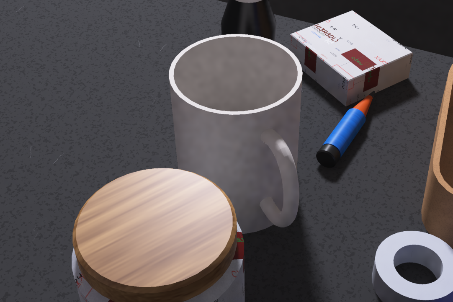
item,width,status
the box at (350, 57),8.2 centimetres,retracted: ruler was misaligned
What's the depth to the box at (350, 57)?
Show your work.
Actual size ≈ 8.1 cm
Opposite edges: (308, 74), (390, 37)
Size in pixels = √((390 − 308)² + (74 − 37)²) = 90 px
Focal length ≈ 700 px
Distance from the camera = focal length × actual size ÷ size in pixels = 700 × 8.1 ÷ 90 = 63.0 cm
